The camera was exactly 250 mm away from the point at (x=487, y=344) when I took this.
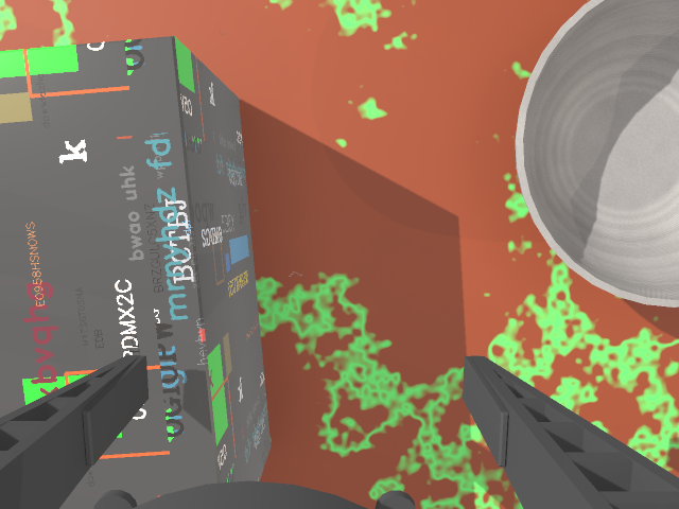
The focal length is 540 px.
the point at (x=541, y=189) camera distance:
227 mm
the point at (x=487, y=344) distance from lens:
250 mm
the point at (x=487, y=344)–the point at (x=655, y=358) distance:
78 mm
